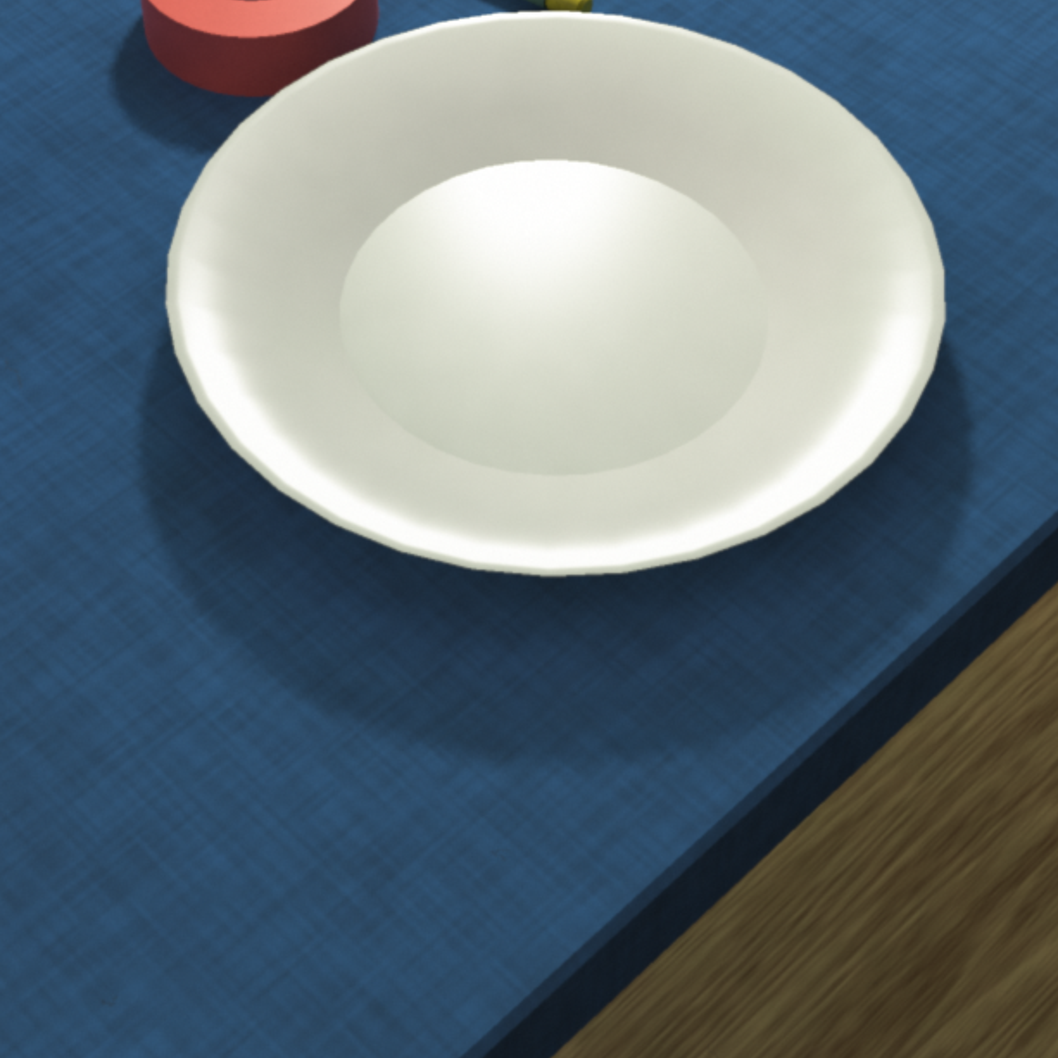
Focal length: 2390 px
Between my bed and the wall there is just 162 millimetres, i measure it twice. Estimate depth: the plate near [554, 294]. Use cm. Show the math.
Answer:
True size ≈ 16.6 cm
Endpoints: (166, 294), (943, 294)
Size in pixels = 943 − 166 = 777 px
Depth = focal length × true size / size in pixels = 2390 × 16.6 / 777 = 51.1 cm
